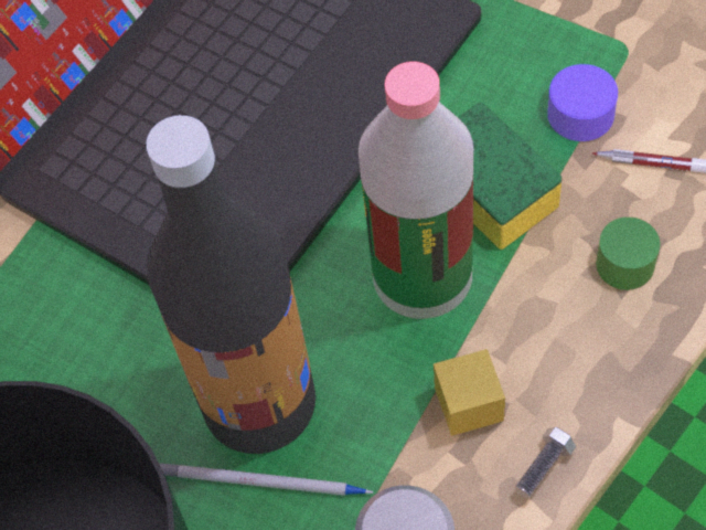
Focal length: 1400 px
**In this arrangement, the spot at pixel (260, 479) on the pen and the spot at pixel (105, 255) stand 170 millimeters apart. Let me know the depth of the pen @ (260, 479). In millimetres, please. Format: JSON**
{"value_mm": 747}

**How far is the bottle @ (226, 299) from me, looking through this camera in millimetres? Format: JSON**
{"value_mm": 619}

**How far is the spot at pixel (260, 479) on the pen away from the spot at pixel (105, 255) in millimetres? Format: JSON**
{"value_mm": 170}

